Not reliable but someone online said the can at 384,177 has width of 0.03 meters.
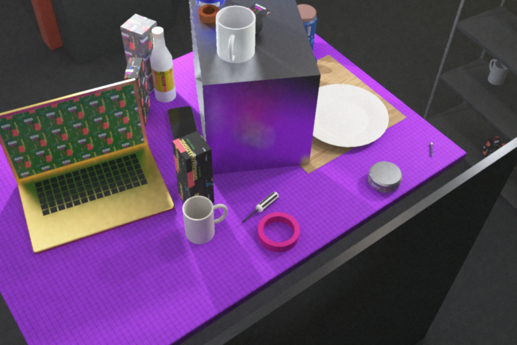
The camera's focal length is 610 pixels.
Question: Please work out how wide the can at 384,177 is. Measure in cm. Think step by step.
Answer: Distance: about 155.2 cm
Endpoints: (369, 173), (401, 181)
Apparent size = sqrt((401 - 369)^2 + (181 - 173)^2) = 33 px
True size = distance * apparent size / focal length = 155.2 * 33 / 610 = 8.4 cm
